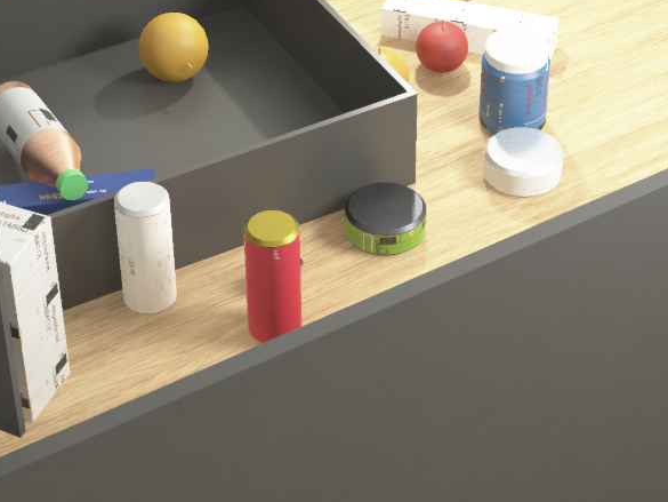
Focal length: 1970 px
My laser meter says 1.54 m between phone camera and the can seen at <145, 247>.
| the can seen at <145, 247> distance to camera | 1.54 m |
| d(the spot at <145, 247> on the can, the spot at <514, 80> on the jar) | 0.38 m |
